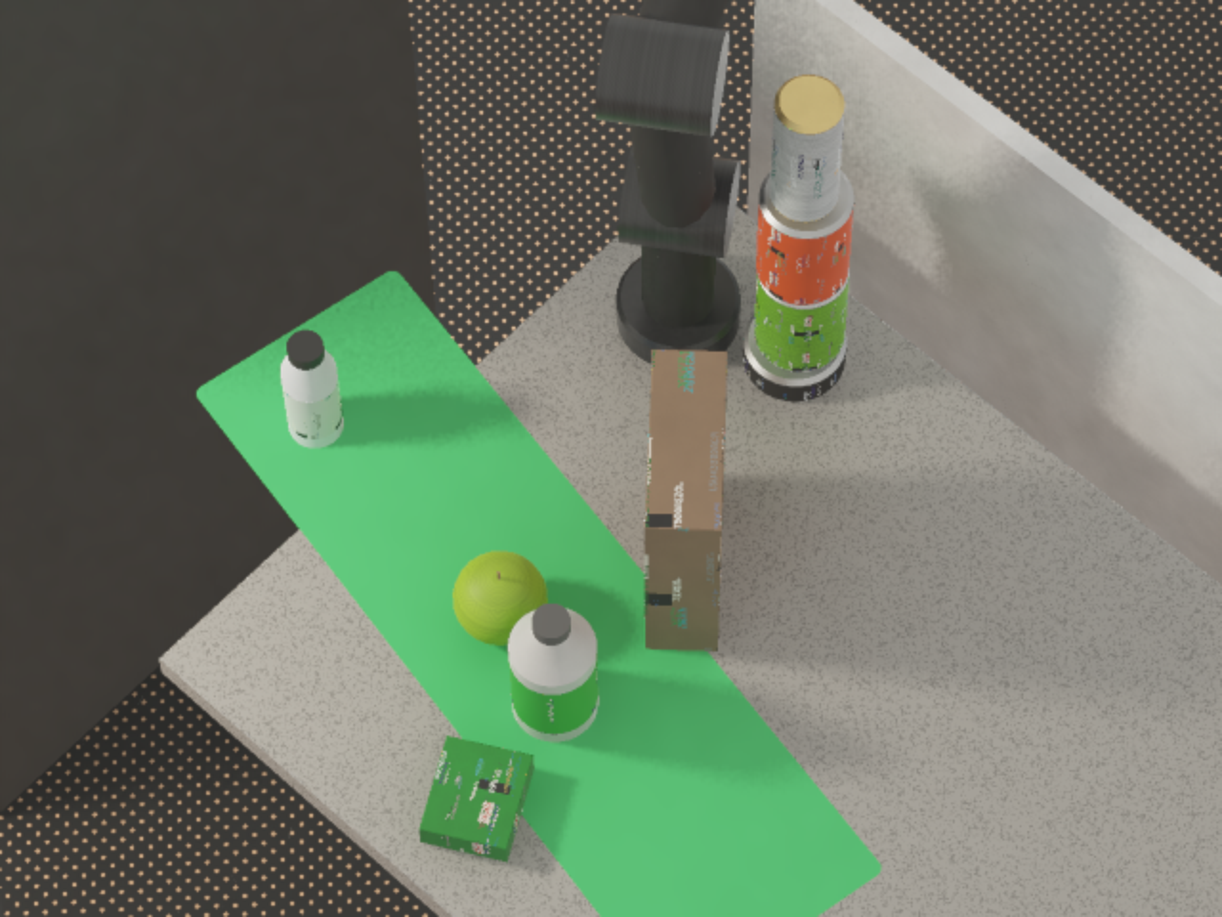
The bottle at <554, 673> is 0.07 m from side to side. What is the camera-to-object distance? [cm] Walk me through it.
Physical size ≈ 7.0 cm (as stated)
Edges: (510, 672), (596, 672)
Size in the image = 596 - 510 = 86 px
Focal length ≈ 4370 px
Depth = focal length × physical size / size in the image = 4370 × 7.0 / 86 = 355.7 cm
